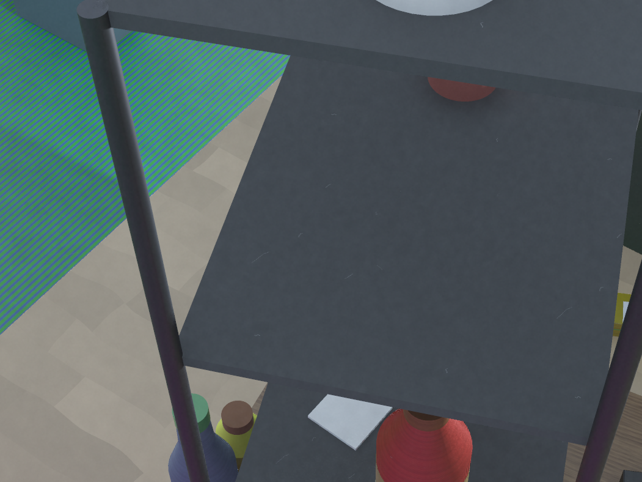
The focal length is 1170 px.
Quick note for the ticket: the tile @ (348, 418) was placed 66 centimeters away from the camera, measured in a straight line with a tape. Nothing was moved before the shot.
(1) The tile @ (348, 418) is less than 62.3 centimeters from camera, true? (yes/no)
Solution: No
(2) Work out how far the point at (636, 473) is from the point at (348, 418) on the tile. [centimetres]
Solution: 26.7 centimeters
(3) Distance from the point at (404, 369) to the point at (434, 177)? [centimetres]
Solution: 10.5 centimeters
